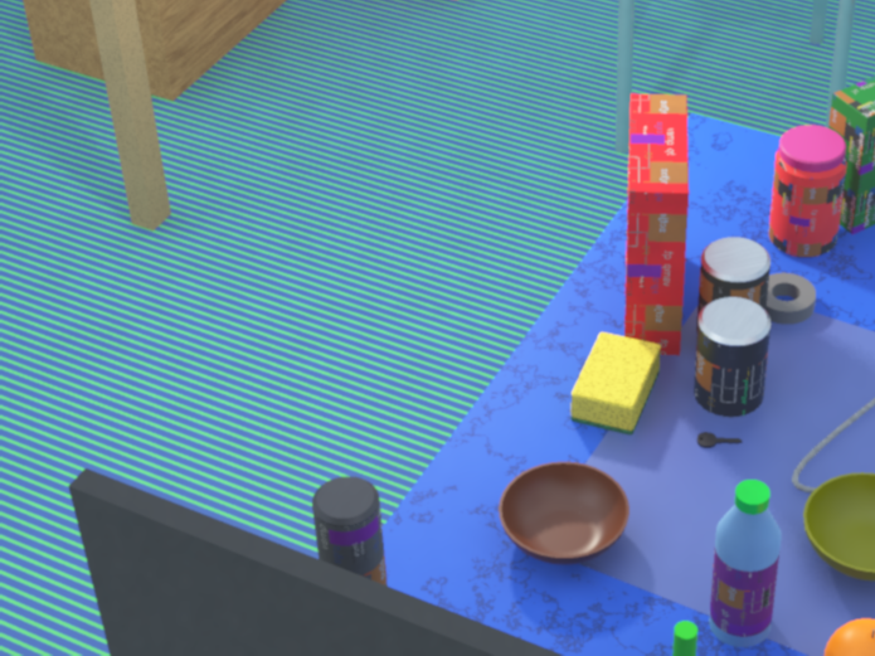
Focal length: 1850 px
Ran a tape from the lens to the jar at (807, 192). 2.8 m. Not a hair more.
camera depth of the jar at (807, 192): 2.8 m
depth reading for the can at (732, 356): 2.5 m
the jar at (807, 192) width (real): 0.1 m
